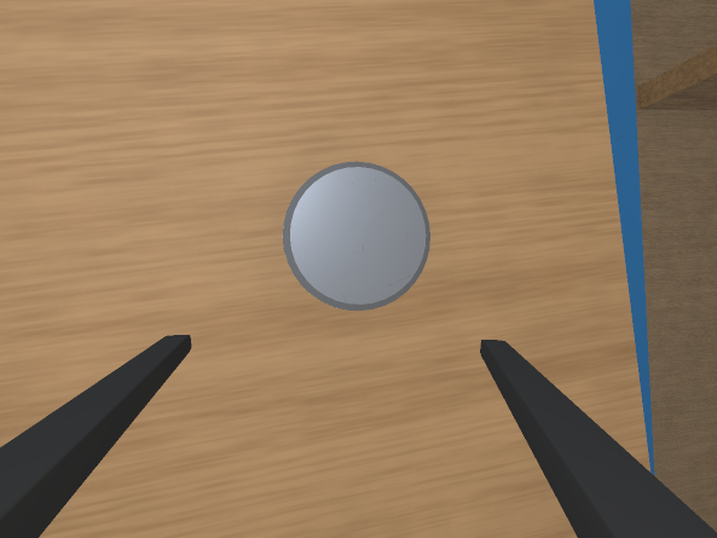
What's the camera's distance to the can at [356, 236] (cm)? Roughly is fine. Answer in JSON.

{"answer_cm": 23}

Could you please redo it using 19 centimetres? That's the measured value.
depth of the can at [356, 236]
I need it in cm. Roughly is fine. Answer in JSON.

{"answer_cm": 19}

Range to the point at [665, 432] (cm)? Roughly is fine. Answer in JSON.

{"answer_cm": 112}

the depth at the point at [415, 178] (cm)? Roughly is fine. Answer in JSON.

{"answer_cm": 22}

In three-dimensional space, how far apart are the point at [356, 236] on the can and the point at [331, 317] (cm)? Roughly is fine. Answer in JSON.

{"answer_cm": 5}

